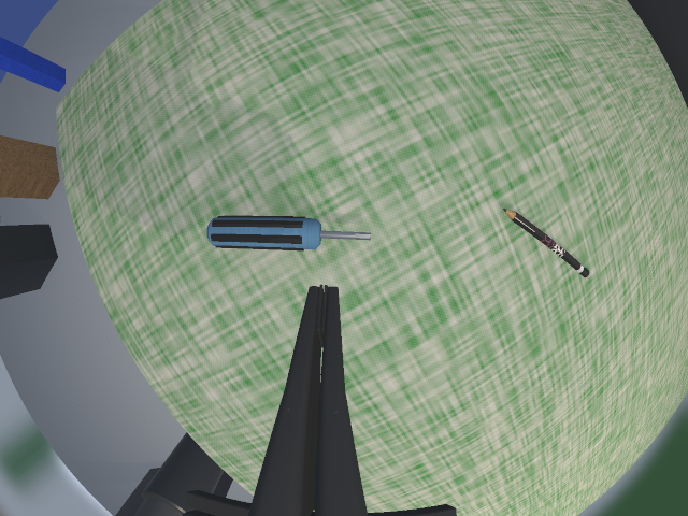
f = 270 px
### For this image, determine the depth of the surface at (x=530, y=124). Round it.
16 cm, roughly.

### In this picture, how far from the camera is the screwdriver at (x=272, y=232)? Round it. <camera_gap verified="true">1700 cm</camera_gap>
I think there's been a mix-up: it looks like 15 cm, not 1700 cm.

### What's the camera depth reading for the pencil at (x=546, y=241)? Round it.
The camera is 17 cm from the pencil at (x=546, y=241).

